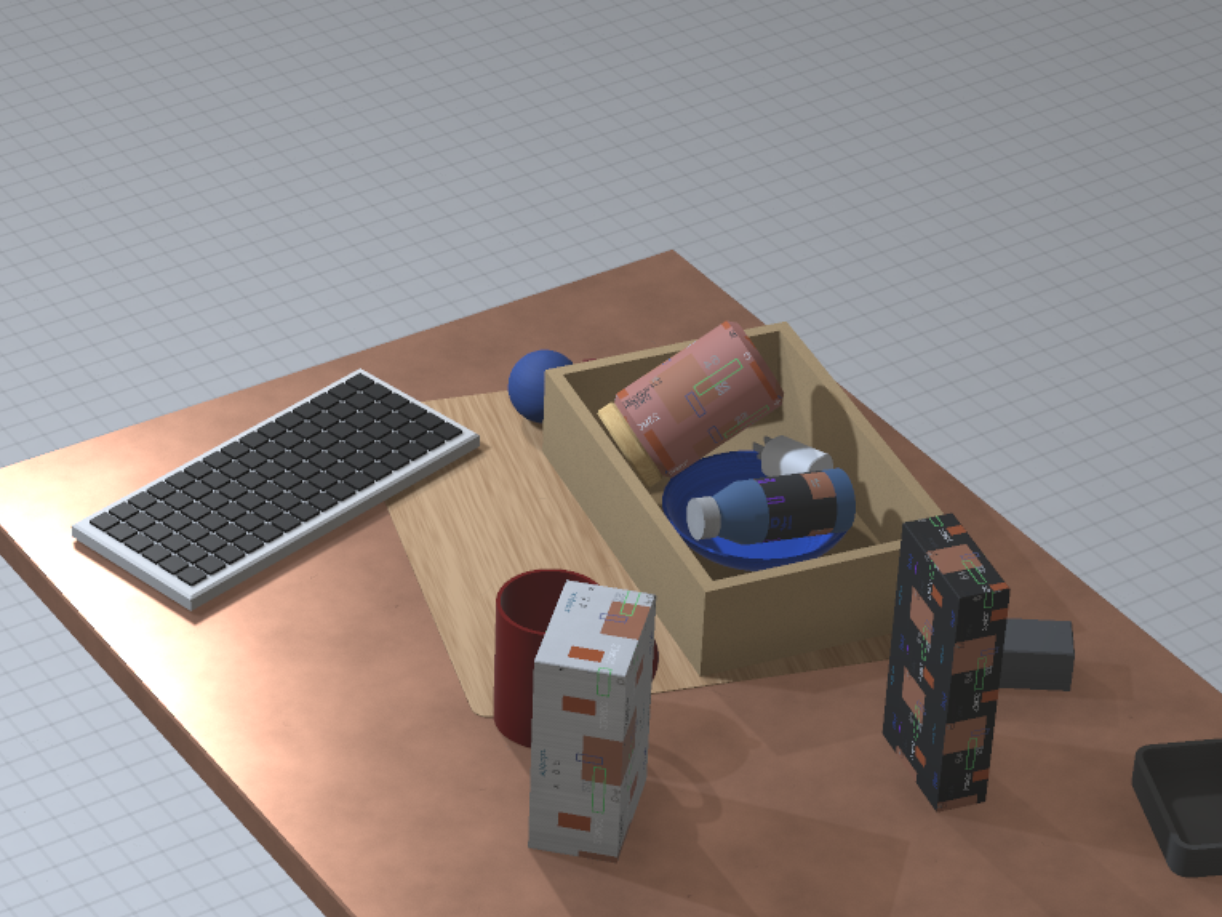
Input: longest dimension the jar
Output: ~0.12 metres
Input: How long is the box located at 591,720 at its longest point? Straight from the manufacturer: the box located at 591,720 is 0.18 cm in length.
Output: That 0.18 cm doesn't fit this picture. I'd estimate 0.18 metres.
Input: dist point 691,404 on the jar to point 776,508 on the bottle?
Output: ~0.11 metres
